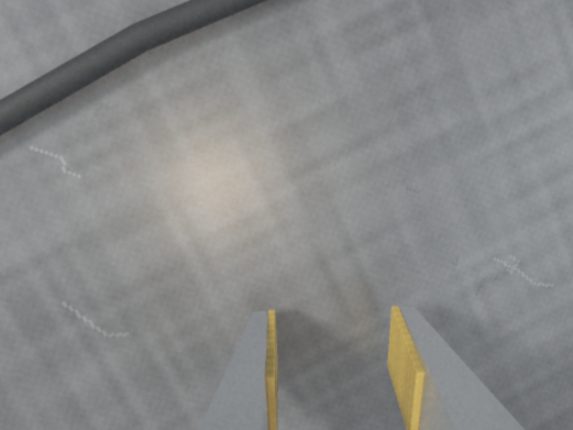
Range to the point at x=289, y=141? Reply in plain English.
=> I'd say 10.8 cm.
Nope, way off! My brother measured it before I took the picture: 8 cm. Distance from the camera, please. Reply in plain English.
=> It's 8 cm, as stated.
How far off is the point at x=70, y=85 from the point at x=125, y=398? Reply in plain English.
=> I get 5.3 cm.
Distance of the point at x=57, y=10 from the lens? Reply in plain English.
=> That's 7.2 cm.
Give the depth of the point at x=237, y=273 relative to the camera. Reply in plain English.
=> It's 8.2 cm away.
